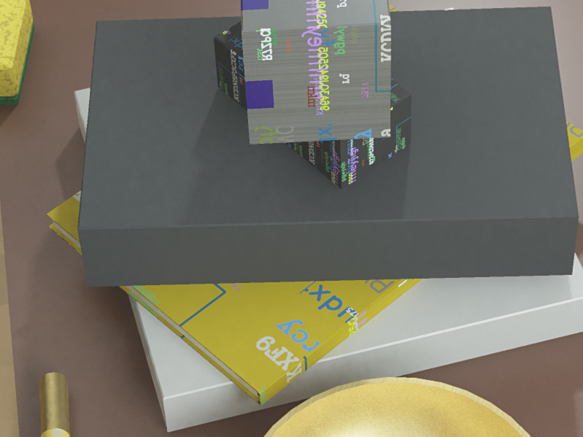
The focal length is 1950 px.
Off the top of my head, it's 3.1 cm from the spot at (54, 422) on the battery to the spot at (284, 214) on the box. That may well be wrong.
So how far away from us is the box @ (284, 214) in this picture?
94.6 cm

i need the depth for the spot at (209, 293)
97.3 cm

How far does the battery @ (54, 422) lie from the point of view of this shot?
95.5 cm

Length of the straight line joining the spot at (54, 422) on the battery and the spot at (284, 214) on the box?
15.3 cm

